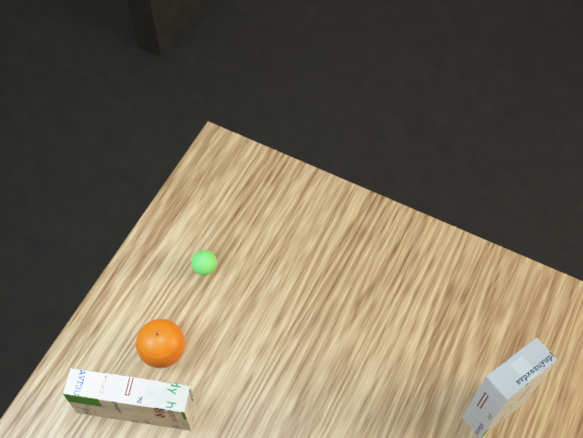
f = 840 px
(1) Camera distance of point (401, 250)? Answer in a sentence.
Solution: Its depth is about 134.3 cm.
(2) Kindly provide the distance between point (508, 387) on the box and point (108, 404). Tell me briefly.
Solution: Straight line: 52.9 cm.
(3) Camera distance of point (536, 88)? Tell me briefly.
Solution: Close to 261.9 cm.
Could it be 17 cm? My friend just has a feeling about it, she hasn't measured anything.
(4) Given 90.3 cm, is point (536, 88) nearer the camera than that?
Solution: No.
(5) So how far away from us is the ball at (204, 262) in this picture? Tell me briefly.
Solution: Roughly 129 cm from the viewpoint.
